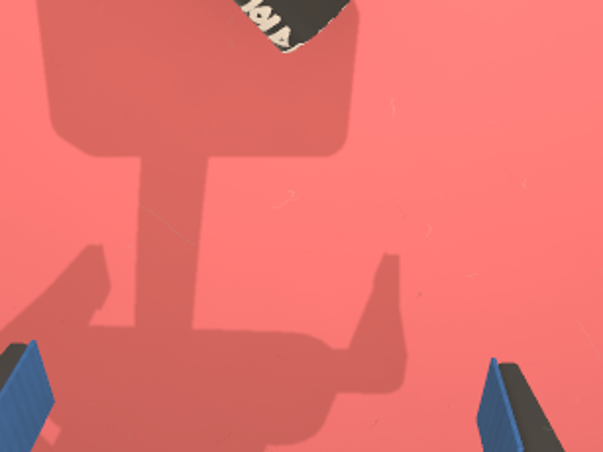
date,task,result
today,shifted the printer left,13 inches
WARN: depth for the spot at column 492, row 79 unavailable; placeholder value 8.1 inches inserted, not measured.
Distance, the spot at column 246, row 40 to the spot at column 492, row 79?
Around 2.6 inches.
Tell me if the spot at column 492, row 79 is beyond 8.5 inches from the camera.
No.
